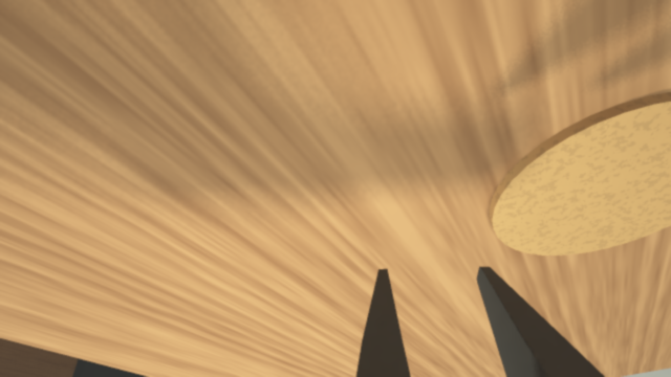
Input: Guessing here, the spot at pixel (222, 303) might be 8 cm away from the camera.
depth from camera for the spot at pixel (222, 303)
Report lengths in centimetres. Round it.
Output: 22 cm
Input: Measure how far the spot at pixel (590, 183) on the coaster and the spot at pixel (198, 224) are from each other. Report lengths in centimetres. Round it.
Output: 15 cm
